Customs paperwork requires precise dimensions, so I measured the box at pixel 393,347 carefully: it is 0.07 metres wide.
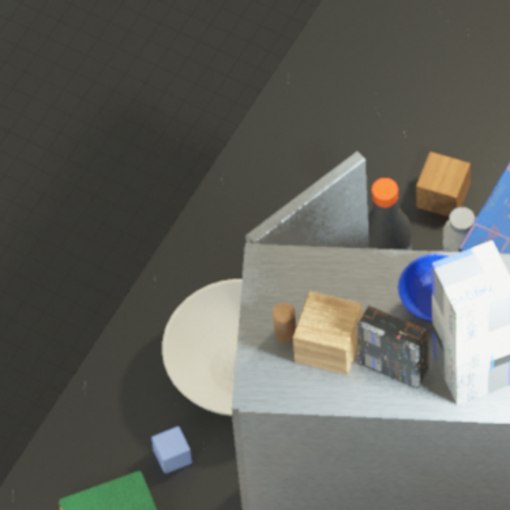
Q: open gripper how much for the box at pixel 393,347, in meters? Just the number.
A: 0.07
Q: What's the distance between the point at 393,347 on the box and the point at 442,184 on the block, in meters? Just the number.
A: 0.68
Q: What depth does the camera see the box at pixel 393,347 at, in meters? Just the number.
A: 3.83
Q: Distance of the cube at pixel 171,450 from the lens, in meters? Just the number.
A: 4.36
